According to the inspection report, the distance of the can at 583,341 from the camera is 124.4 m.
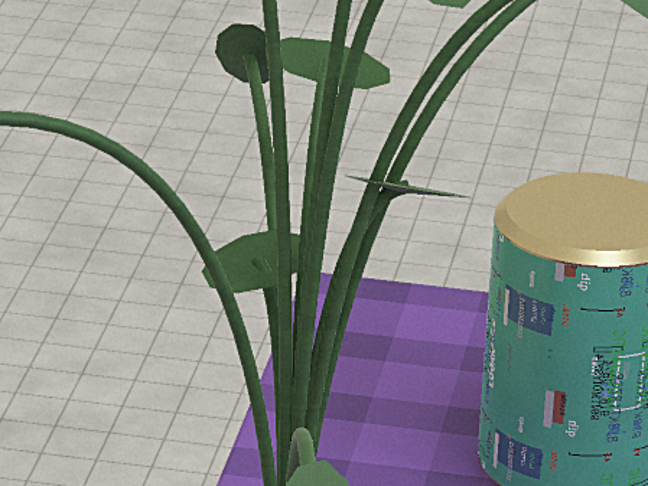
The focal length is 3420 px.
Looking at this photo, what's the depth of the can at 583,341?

124.4 m can't be right. It looks like about 124.4 centimeters.

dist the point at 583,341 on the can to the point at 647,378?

3.2 centimeters

